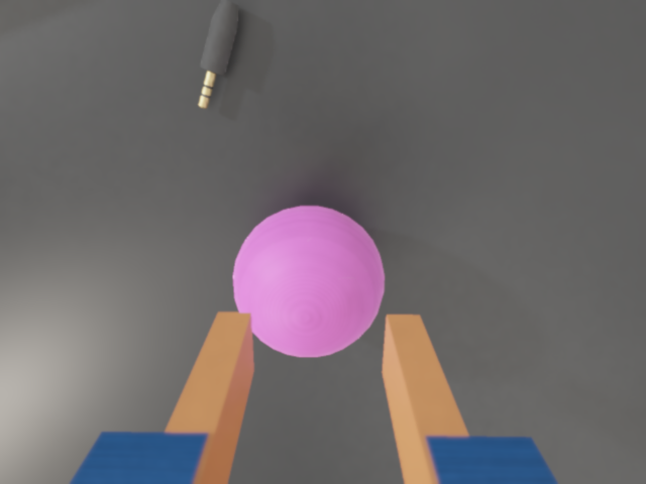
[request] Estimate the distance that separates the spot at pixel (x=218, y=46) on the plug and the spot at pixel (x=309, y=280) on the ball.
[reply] ~0.091 metres
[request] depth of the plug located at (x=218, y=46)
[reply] ~0.16 metres
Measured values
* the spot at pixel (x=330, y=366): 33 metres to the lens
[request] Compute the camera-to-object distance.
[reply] I think there's been a mix-up: it looks like 0.216 metres, not 33 metres.
